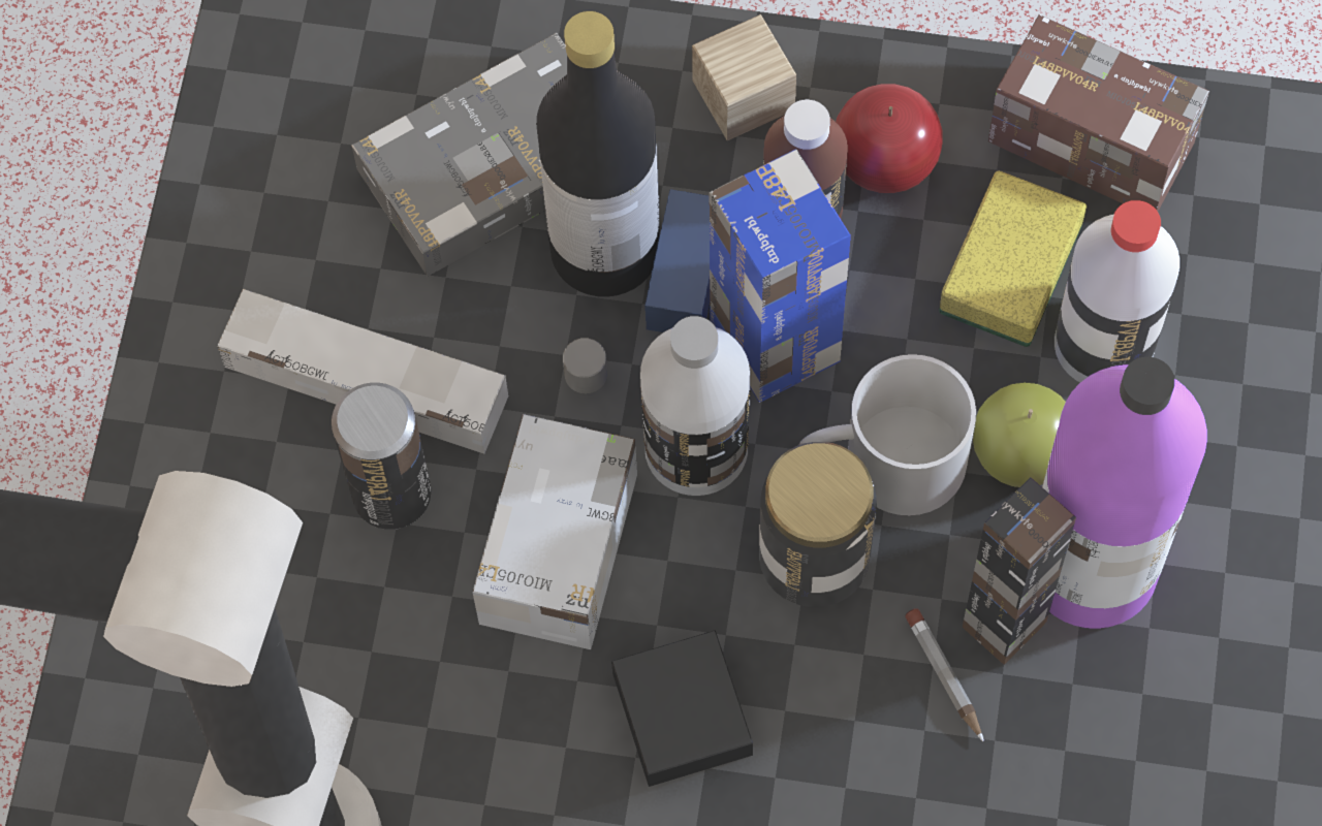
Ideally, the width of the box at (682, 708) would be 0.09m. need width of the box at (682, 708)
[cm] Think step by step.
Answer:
Depth ≈ 209.8 cm
Edge pixels: (629, 724), (735, 691)
Size in the image = sqrt((735 - 629)^2 + (724 - 691)^2) = 111 px
Focal length ≈ 3260 px
True size = depth * size in the image / focal length = 209.8 * 111 / 3260 = 7.1 cm
